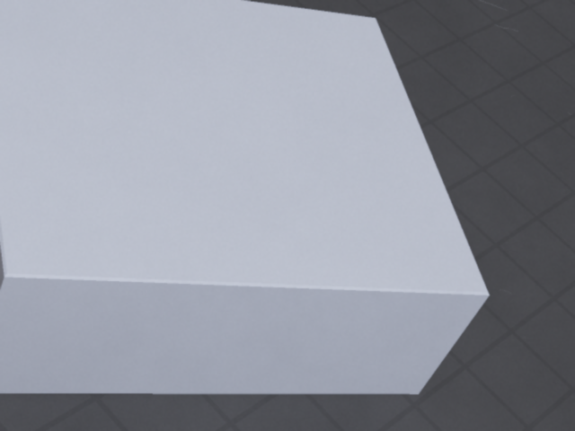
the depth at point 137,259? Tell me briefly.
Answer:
Around 44.8 cm.
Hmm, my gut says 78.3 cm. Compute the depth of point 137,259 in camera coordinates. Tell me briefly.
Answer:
44.8 cm or so.
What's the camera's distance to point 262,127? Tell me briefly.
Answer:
51.9 cm, roughly.
